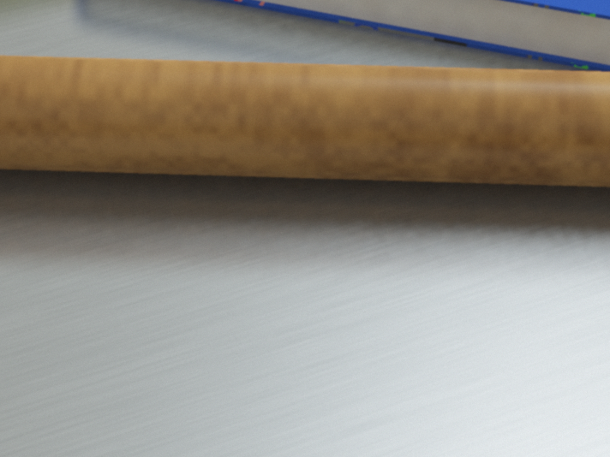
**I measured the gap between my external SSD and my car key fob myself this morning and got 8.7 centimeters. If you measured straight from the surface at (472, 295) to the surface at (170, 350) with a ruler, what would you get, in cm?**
6.3 centimetres

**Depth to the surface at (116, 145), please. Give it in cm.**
38.2 centimetres

